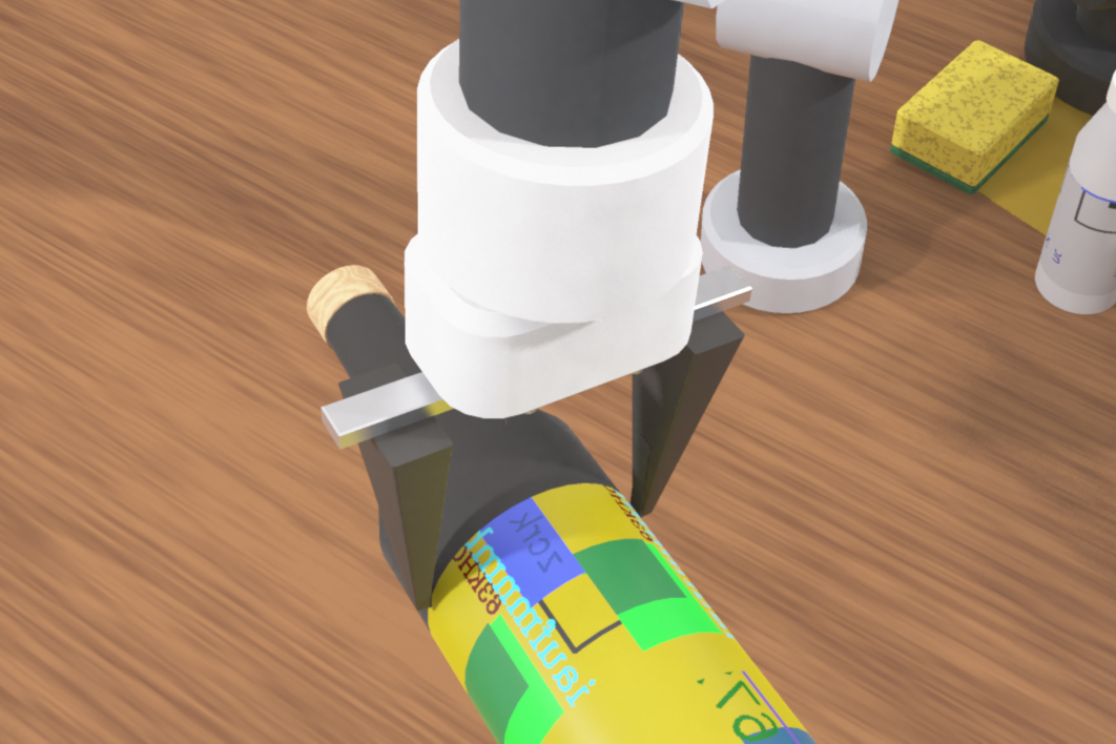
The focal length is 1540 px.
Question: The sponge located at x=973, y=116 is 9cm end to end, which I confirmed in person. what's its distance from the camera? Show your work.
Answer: Physical span ≈ 9.0 cm (your figure)
Edges: (920, 168), (1024, 63)
Span in the image = √((1024 − 920)² + (168 − 63)²) = 148 px
Depth = focal length × physical span ÷ span in the image = 1540 × 9.0 ÷ 148 = 93.6 cm
